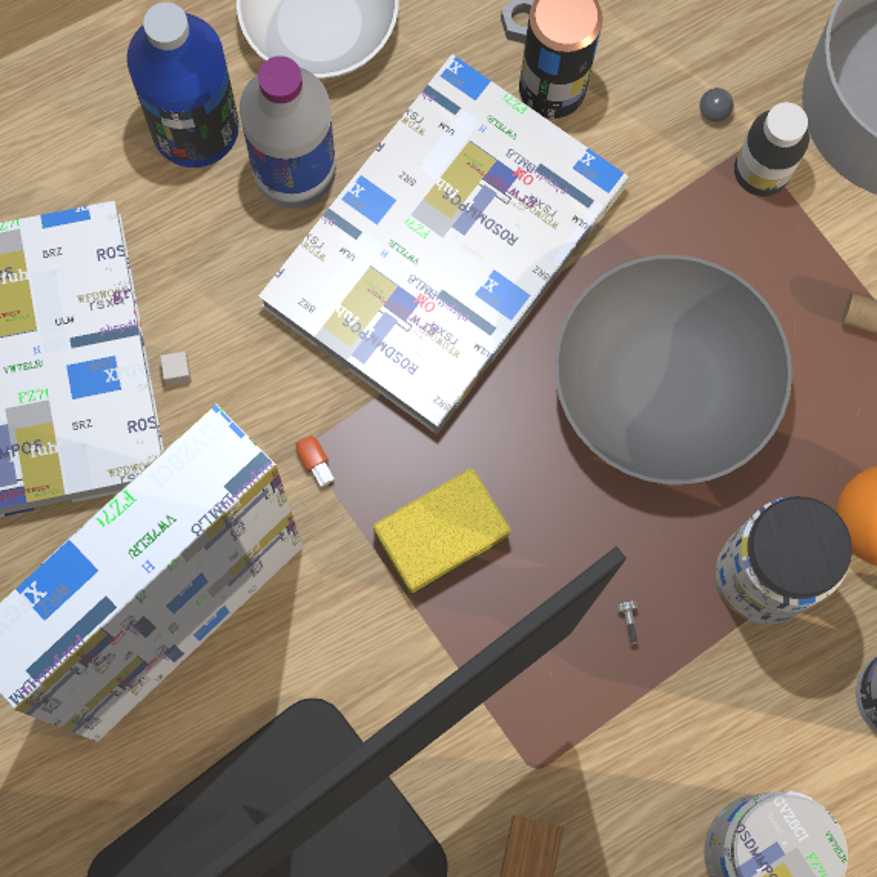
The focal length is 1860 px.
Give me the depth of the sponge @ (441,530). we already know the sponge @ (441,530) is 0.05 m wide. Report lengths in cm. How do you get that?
Real span ≈ 5.0 cm (given)
Endpoints: (422, 497), (461, 565)
Span in the image = √((461 - 422)² + (565 - 497)²) = 78 px
Distance from the camera = focal length × real span / span in the image = 1860 × 5.0 / 78 = 119.2 cm
